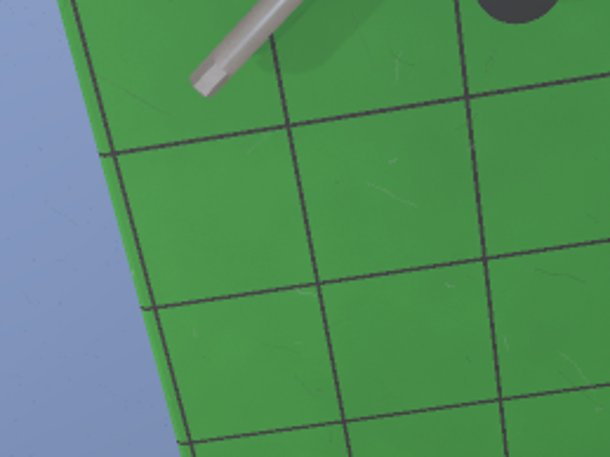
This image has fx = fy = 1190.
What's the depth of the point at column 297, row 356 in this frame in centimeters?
40 cm.
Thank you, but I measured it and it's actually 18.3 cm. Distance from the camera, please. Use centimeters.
18.3 cm.
